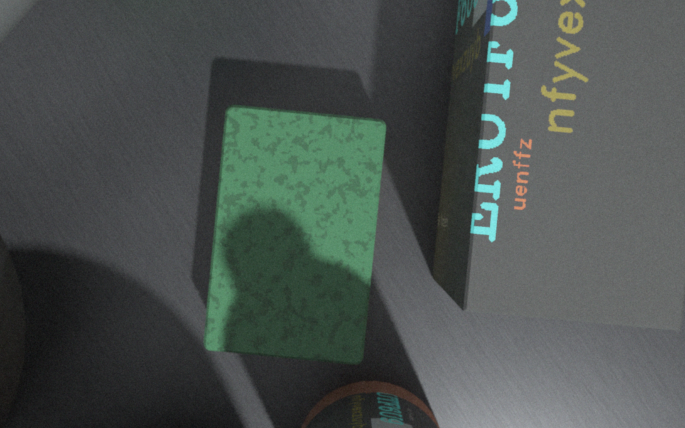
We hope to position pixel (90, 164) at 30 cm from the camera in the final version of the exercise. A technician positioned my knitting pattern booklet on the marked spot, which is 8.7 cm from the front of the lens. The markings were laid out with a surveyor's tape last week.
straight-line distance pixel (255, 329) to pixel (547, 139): 12.1 cm
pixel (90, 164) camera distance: 26.8 cm
